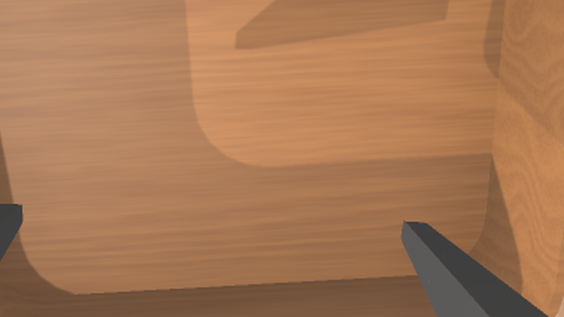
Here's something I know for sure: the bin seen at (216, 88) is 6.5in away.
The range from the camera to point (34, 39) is 6in.
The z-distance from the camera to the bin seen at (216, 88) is 6.5in.
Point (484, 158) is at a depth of 7.2in.
